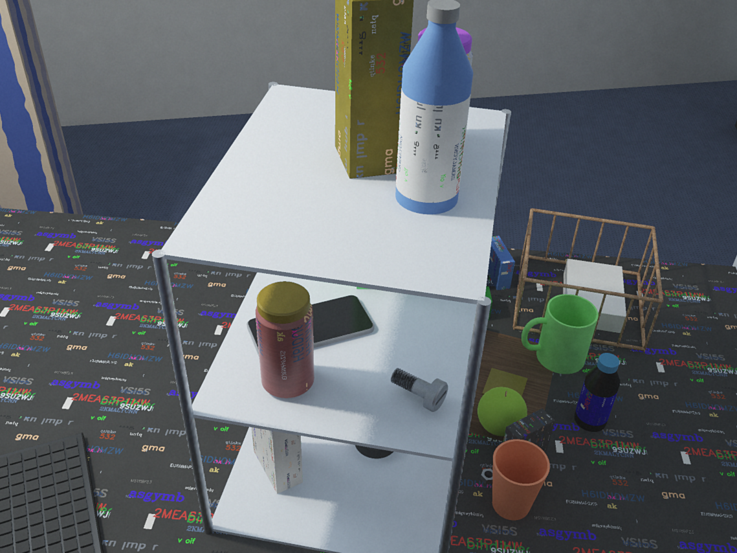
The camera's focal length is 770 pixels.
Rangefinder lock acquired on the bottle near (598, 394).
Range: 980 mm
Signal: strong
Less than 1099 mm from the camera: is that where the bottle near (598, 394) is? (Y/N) Y
